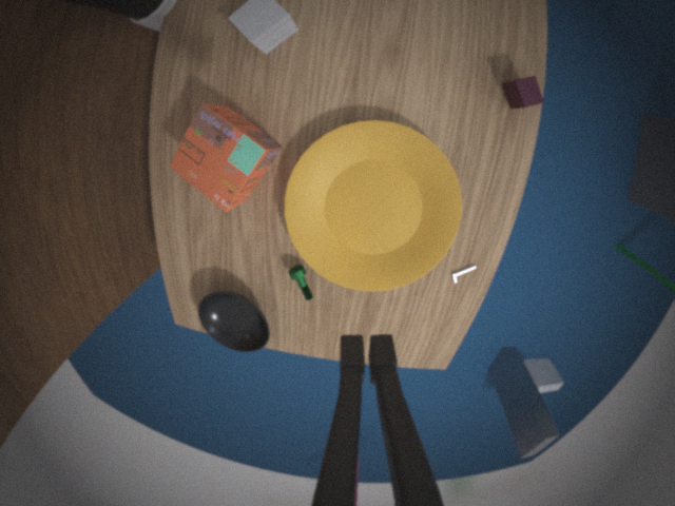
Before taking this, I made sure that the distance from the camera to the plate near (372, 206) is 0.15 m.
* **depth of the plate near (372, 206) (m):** 0.15
